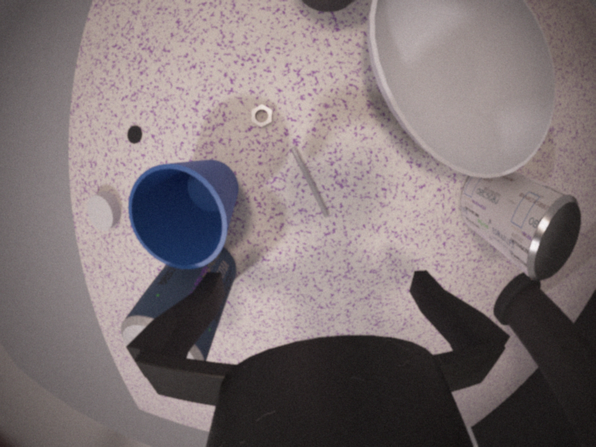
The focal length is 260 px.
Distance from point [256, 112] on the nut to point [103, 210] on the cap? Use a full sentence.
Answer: Measured in 3D, the distance from point [103, 210] on the cap to point [256, 112] on the nut is 18.7 cm.
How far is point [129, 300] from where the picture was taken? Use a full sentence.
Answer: The depth of point [129, 300] is 27.9 cm.
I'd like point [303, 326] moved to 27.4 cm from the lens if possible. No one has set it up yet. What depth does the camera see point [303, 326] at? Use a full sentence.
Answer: The camera sees point [303, 326] at a depth of 28.6 cm.
